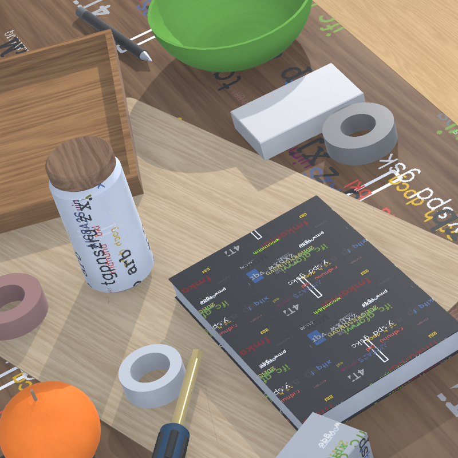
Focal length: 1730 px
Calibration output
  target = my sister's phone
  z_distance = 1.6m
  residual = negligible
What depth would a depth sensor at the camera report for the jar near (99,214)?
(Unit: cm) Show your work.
Actual span ≈ 13.5 cm
Edge pixels: (71, 139), (126, 289)
Apparent span = √((126 - 71)² + (289 - 139)²) = 160 px
Depth = focal length × actual span / apparent span = 1730 × 13.5 / 160 = 146.0 cm
